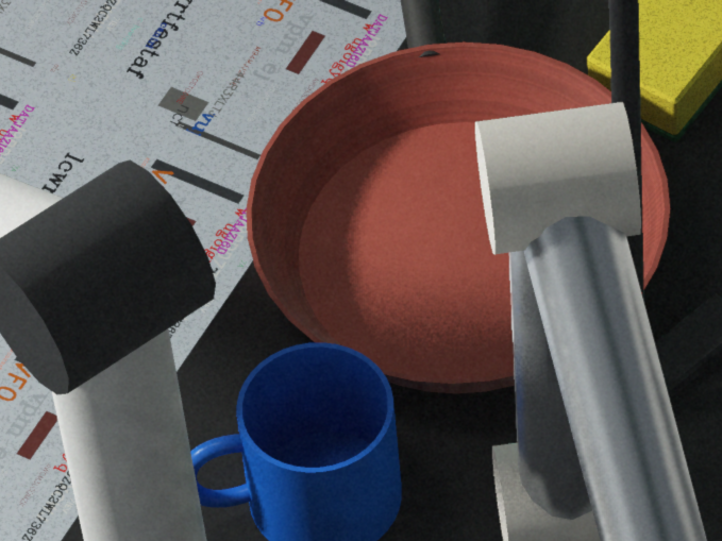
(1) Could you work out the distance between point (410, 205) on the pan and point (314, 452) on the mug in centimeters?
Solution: approx. 18 cm
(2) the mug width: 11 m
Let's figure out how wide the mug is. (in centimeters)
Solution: That 11 m doesn't fit this picture. I'd estimate 11 cm.
